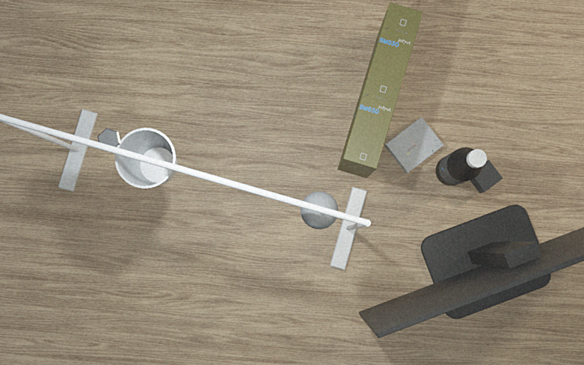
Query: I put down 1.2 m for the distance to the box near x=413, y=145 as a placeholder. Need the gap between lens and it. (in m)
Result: Roughly 1.5 m.
